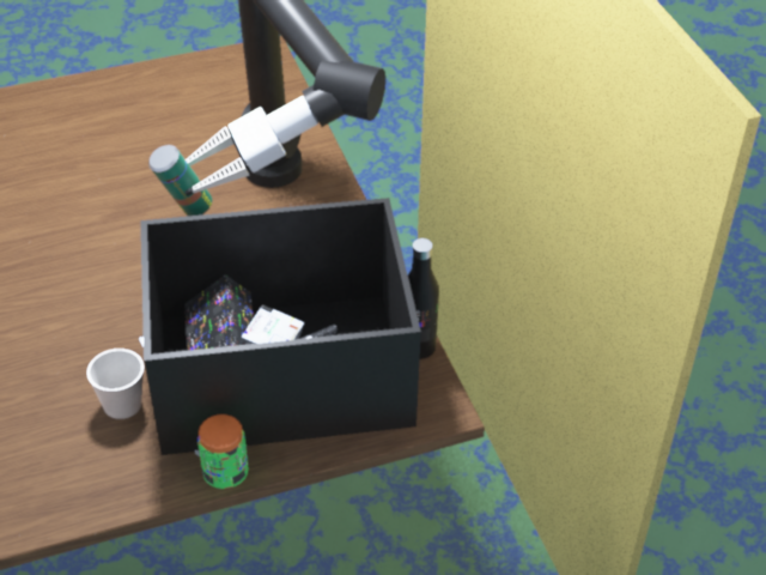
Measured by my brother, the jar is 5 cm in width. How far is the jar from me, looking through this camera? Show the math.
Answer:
Actual size ≈ 5.0 cm (as stated)
Edge pixels: (200, 453), (245, 449)
Apparent size = √((245 − 200)² + (453 − 449)²) = 45 px
Focal length ≈ 1270 px
Distance = focal length × actual size / apparent size = 1270 × 5.0 / 45 = 141.1 cm
